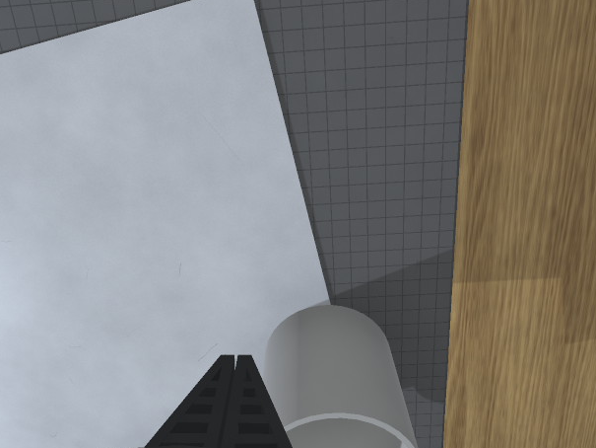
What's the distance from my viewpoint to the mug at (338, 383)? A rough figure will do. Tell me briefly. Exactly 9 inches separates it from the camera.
Using the given value, 9 inches.
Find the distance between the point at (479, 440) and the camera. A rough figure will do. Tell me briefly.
45 inches from the camera.
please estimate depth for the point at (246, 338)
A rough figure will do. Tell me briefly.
12 inches from the camera.
